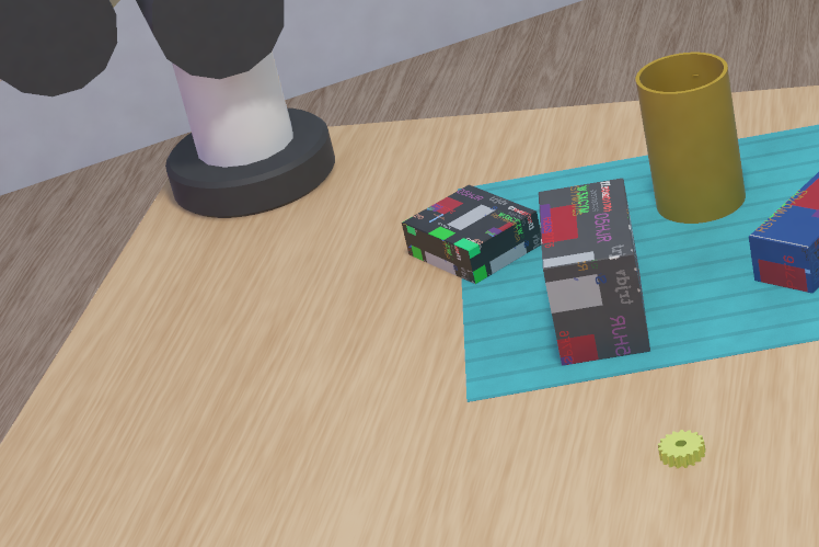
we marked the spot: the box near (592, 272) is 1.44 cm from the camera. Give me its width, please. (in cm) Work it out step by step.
1.44 cm can't be right, so I'll go by the picture.
Depth ≈ 143.5 cm
Endpoints: (545, 279), (637, 264)
Size in the image = √((637 − 545)² + (279 − 264)²) = 93 px
Focal length ≈ 2080 px
True size = depth × size in the image ÷ focal length = 143.5 × 93 ÷ 2080 = 6.4 cm
